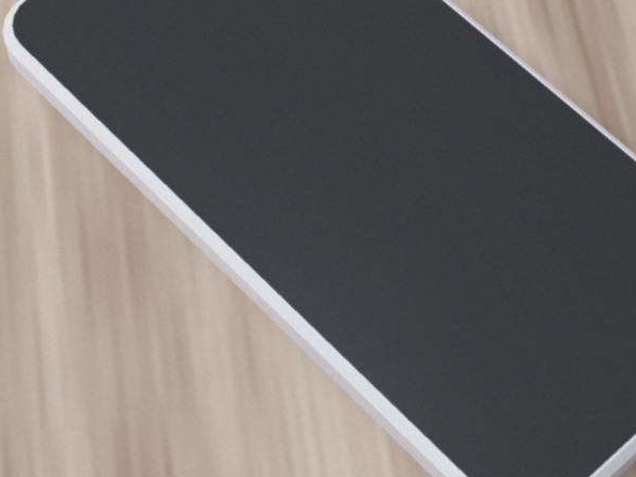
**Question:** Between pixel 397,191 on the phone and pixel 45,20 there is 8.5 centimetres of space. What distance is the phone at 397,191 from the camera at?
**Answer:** about 33.9 centimetres

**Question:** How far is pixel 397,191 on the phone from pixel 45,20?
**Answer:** 8.5 centimetres

